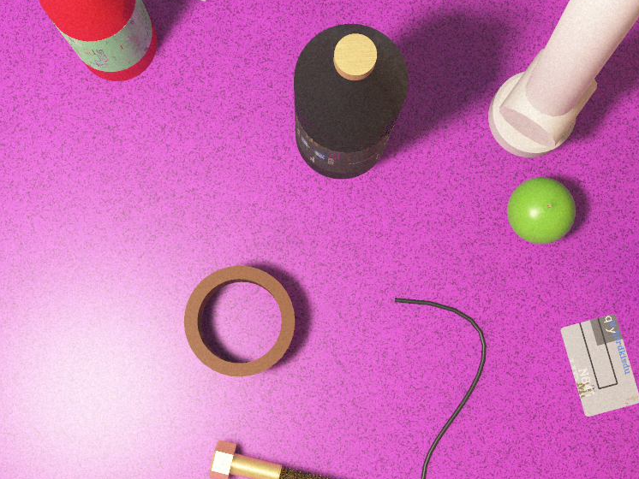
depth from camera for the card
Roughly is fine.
113 cm
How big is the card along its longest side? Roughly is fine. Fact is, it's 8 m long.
That 8 m doesn't fit this picture. I'd estimate 8 cm.
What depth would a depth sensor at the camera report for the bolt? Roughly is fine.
110 cm
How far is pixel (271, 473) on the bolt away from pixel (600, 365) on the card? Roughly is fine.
32 cm
